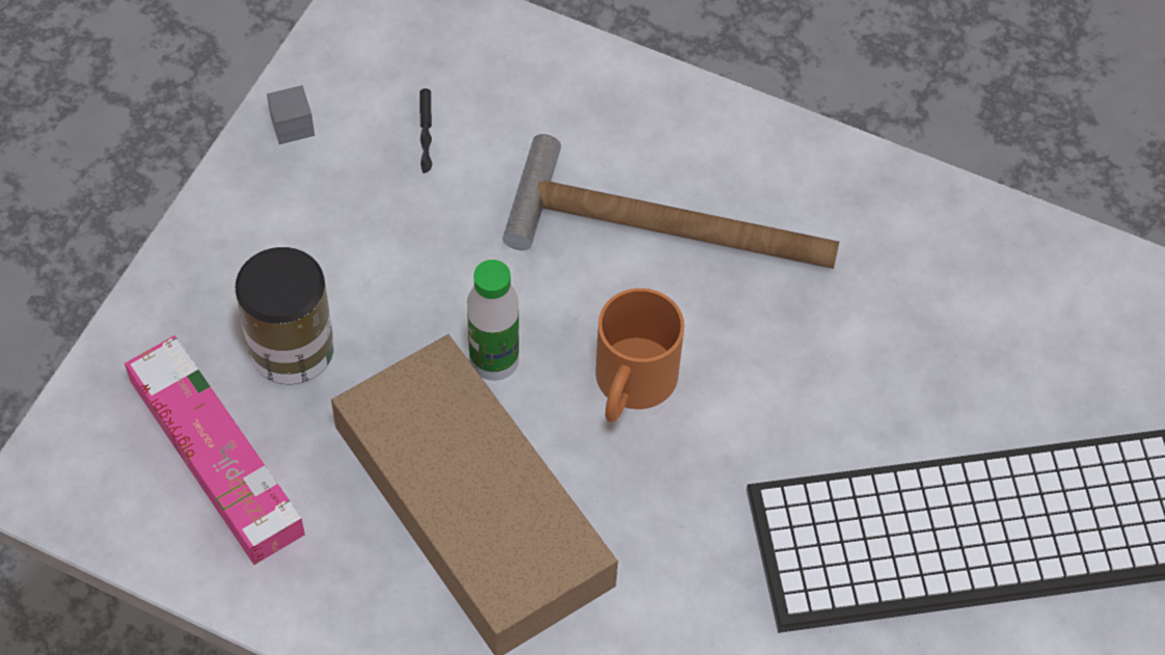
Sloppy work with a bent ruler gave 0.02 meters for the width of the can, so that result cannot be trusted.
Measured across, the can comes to 0.07 meters.
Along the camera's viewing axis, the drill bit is 1.98 meters out.
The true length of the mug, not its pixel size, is 0.1 meters.
